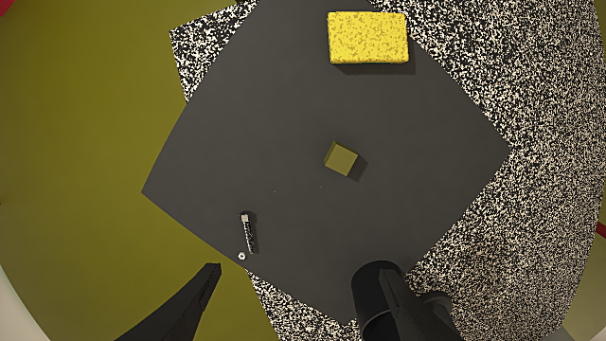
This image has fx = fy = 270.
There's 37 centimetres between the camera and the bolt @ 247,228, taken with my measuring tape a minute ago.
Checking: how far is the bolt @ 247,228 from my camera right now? 37 centimetres.
